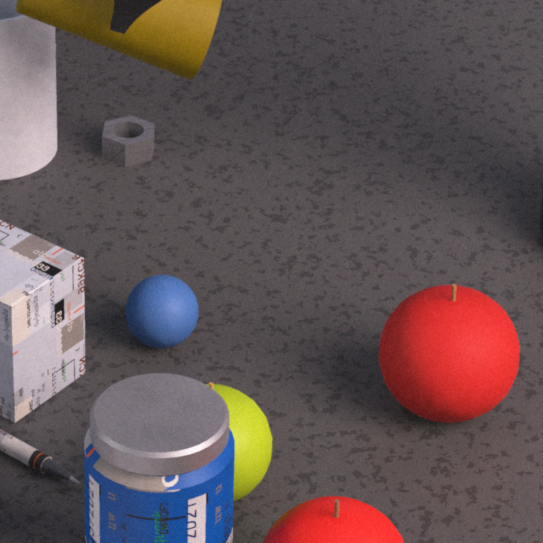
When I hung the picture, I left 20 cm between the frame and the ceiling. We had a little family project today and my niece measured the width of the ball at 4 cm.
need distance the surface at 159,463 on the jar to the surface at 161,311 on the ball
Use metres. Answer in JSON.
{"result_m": 0.23}
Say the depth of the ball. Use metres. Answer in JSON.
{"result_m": 1.53}
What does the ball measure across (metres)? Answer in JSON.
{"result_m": 0.04}
